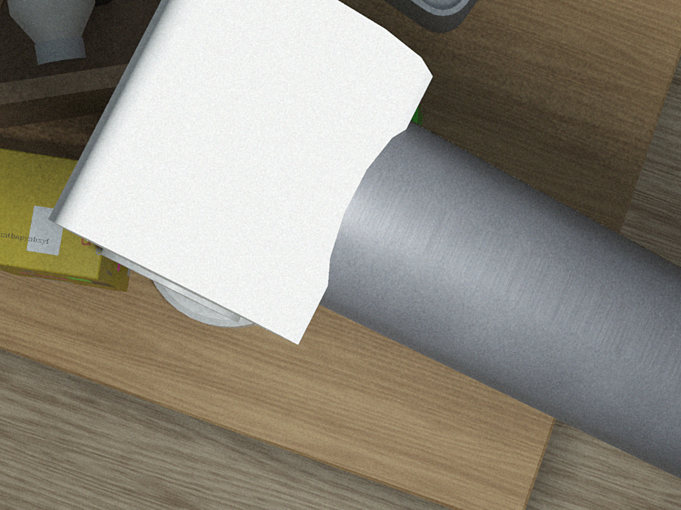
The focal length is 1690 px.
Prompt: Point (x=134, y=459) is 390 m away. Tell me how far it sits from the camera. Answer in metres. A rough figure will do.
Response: I think there's been a mix-up: it looks like 1.73 m, not 390 m.

